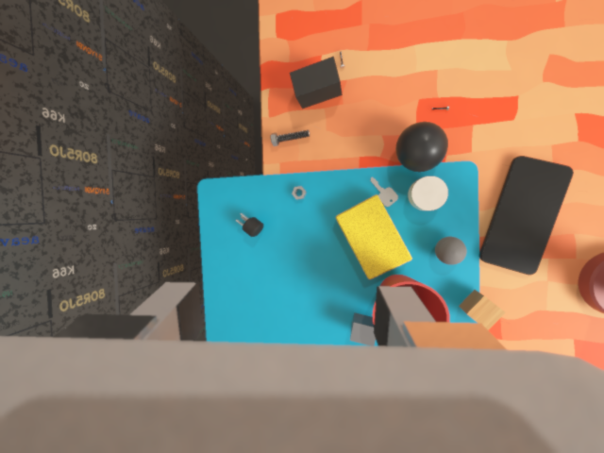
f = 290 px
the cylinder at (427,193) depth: 40.1 cm
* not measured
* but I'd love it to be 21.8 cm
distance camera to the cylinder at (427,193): 40.1 cm
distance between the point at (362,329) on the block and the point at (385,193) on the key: 20.3 cm
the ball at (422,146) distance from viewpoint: 36.7 cm
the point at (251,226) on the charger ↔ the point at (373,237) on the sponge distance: 18.5 cm
